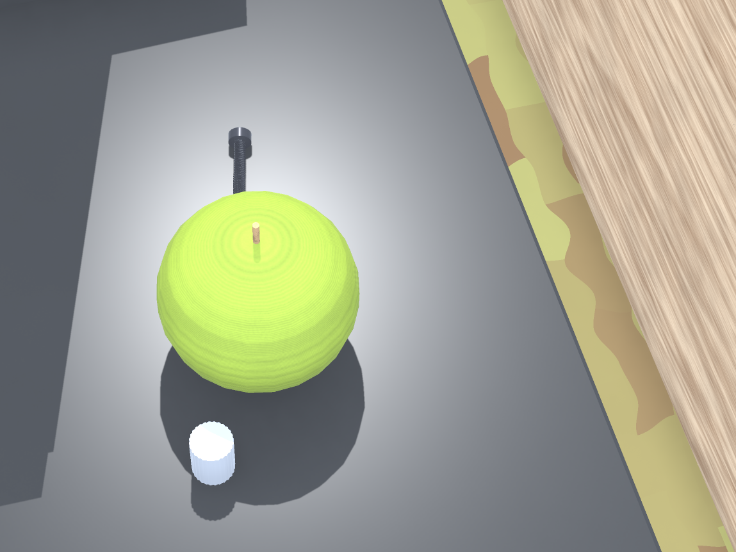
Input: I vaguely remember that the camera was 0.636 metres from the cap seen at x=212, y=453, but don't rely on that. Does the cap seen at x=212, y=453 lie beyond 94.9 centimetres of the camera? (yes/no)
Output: no
